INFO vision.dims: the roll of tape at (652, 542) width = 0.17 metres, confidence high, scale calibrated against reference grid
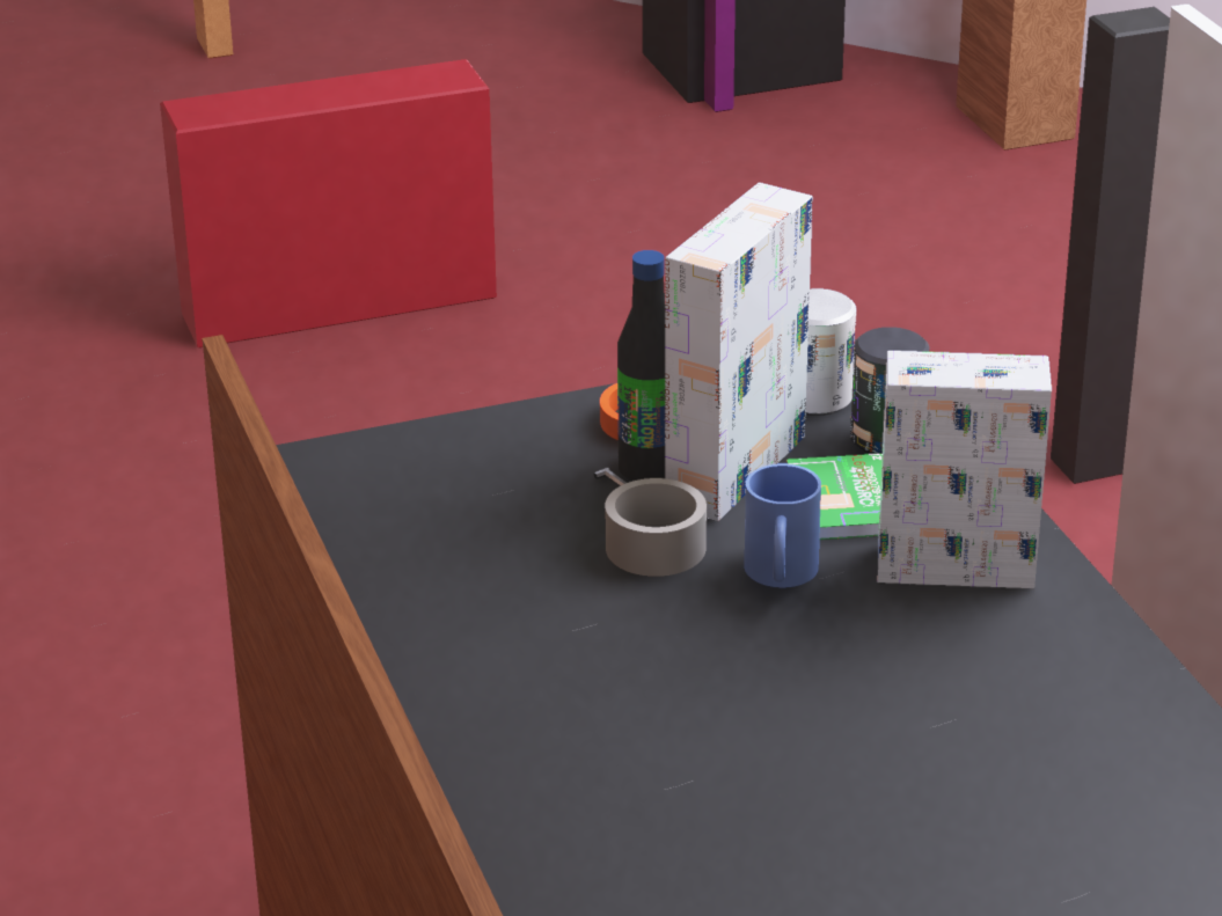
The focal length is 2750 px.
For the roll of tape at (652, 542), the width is 0.17 metres.
